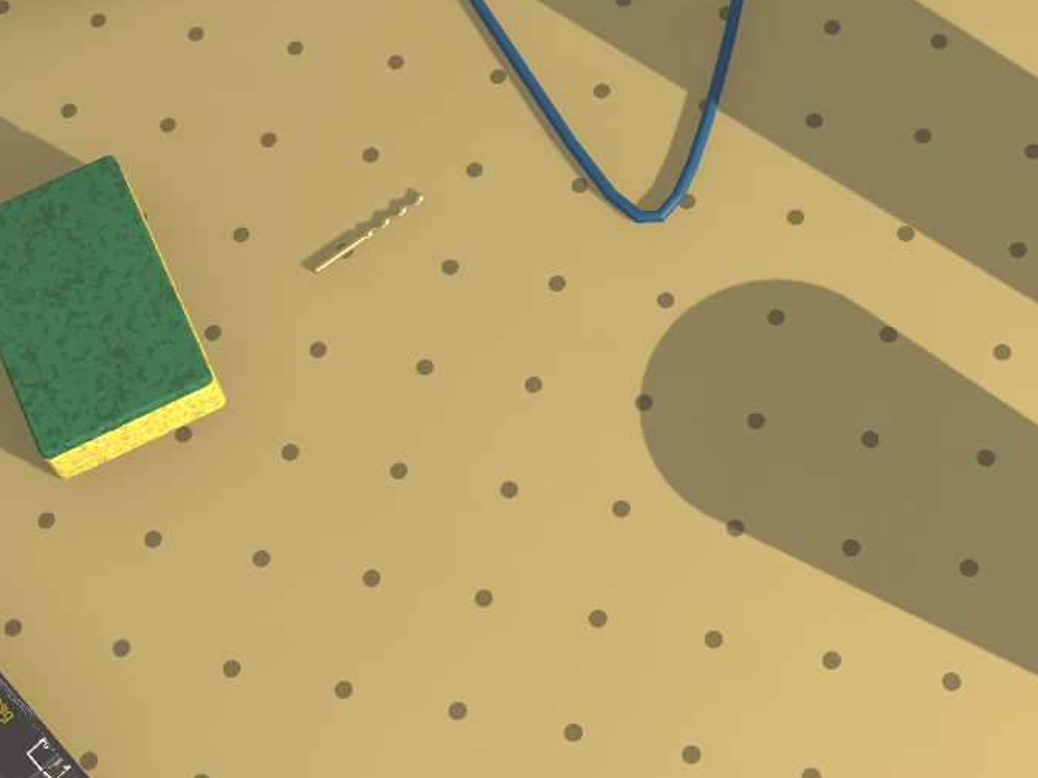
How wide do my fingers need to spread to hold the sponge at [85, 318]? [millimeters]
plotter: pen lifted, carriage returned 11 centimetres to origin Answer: About 68 mm.
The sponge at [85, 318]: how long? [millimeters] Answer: About 109 mm.
